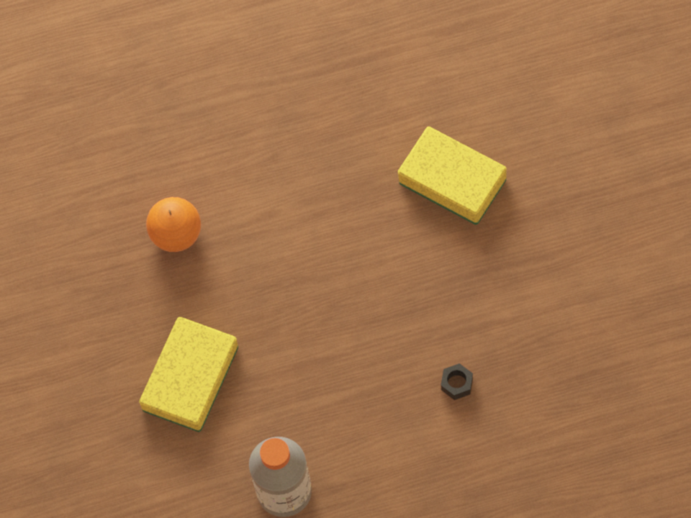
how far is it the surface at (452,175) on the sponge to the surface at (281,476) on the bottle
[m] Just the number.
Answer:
0.42
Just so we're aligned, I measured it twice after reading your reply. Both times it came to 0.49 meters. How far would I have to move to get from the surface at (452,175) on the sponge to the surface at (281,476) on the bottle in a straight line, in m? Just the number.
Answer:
0.49
